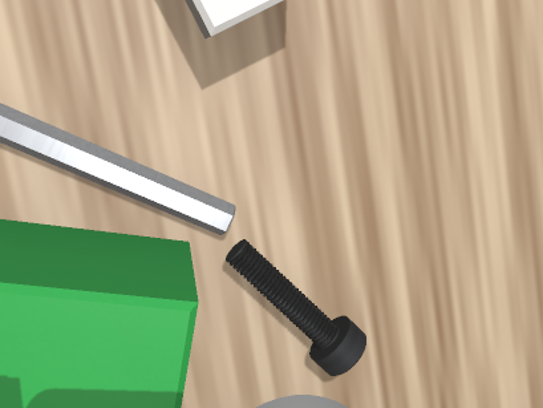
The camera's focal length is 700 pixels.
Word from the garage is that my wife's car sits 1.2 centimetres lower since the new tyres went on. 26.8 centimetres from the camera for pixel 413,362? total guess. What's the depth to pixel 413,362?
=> 21 centimetres.
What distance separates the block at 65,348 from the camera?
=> 14 centimetres.
